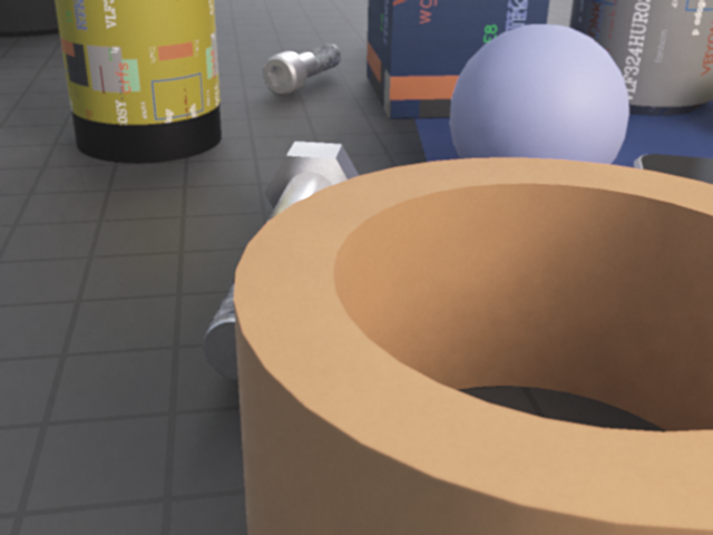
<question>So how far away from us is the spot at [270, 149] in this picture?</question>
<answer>12.5 inches</answer>
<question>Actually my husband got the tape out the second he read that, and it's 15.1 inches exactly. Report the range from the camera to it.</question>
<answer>15.1 inches</answer>
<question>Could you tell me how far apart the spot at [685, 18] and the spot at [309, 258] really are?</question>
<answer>13.1 inches</answer>
